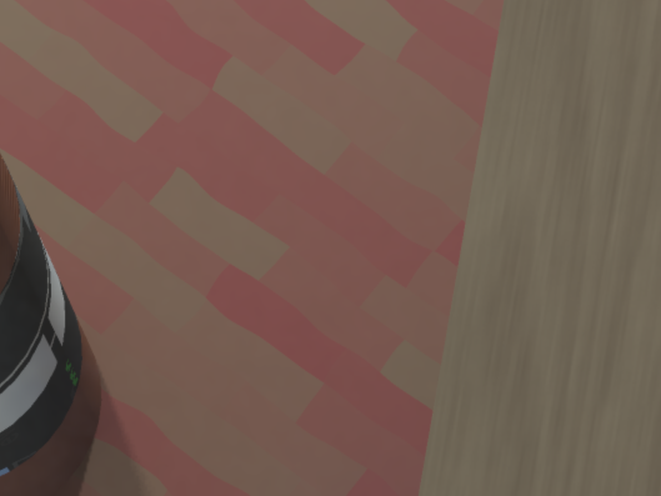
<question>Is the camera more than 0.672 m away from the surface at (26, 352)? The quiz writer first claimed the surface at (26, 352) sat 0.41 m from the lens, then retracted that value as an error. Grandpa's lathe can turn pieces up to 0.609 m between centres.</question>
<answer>Yes.</answer>
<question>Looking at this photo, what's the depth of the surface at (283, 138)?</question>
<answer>I'd estimate 1.146 m.</answer>
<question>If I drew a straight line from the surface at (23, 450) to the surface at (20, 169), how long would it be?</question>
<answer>About 0.115 m.</answer>
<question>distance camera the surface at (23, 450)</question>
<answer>About 1.068 m from the camera.</answer>
